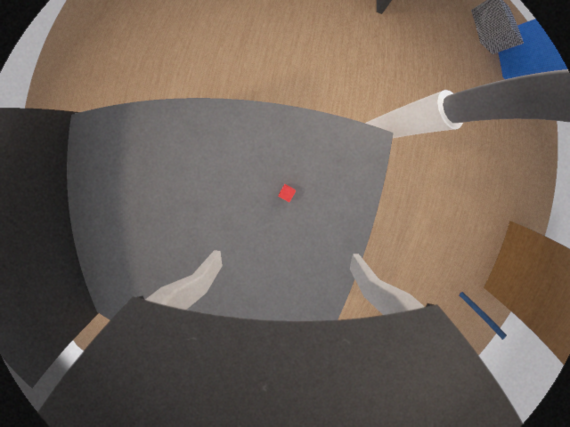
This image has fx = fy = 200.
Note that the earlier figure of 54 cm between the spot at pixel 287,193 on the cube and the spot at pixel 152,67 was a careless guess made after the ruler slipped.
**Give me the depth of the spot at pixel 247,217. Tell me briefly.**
Around 36 cm.

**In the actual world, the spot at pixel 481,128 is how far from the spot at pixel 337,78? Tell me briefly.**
It's about 127 cm.

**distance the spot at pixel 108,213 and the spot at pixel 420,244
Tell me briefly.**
The distance is about 163 cm.

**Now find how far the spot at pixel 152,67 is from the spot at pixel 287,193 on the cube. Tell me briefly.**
My estimate is 141 cm.

